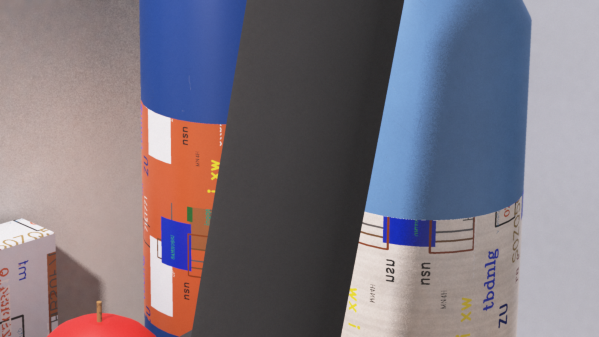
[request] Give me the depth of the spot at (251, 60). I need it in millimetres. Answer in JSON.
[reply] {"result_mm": 743}
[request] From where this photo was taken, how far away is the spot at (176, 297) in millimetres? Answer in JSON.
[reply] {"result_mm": 1042}
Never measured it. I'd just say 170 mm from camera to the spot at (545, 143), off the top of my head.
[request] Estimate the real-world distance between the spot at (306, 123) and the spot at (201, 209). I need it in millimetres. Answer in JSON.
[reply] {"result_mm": 289}
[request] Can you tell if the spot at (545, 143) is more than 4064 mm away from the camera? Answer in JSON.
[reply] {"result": false}
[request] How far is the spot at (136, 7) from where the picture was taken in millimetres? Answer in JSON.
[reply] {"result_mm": 1071}
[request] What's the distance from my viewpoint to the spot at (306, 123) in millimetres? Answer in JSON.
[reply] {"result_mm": 737}
